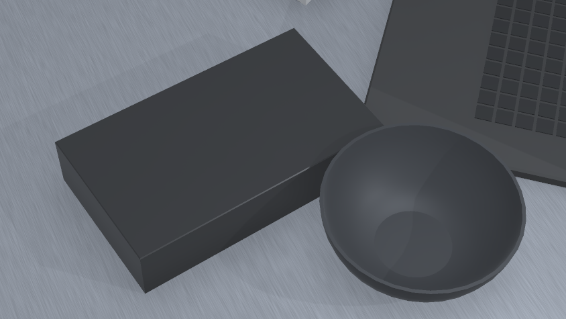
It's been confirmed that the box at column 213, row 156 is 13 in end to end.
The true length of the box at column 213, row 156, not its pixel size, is 13 in.
